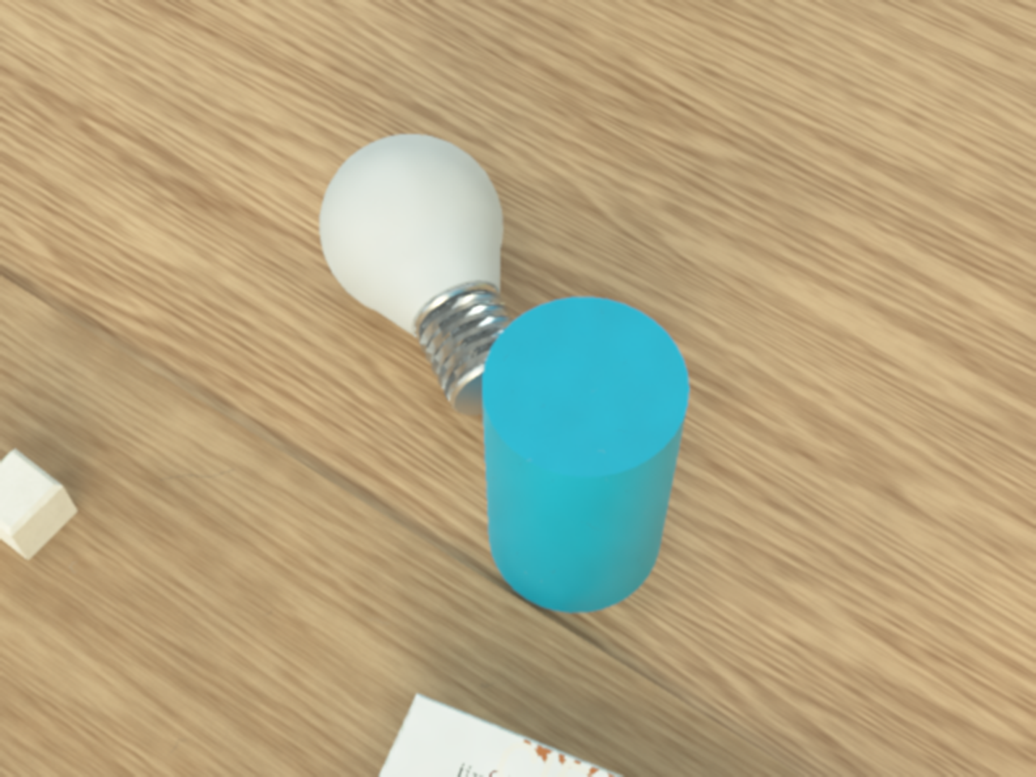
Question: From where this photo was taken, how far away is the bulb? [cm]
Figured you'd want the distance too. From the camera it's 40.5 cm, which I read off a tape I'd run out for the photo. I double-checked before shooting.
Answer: 40.5 cm

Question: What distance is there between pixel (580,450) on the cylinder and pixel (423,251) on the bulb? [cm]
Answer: about 9.4 cm

